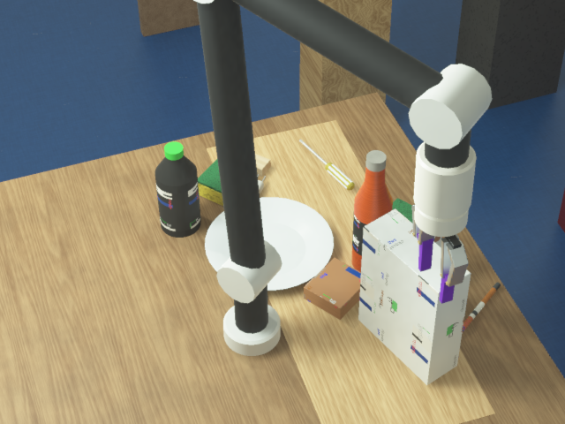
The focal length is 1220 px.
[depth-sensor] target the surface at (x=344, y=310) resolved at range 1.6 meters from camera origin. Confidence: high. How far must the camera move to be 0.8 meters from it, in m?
0.8 meters
